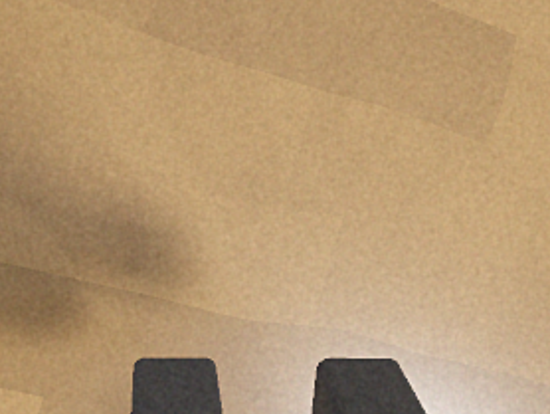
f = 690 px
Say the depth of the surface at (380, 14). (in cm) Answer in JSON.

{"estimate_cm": 11.8}

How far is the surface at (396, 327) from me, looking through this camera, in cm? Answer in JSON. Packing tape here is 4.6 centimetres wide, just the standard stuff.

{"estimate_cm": 12.6}

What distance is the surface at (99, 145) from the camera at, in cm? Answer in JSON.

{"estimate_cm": 10}

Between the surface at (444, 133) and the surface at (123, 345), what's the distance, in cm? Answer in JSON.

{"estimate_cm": 6.6}

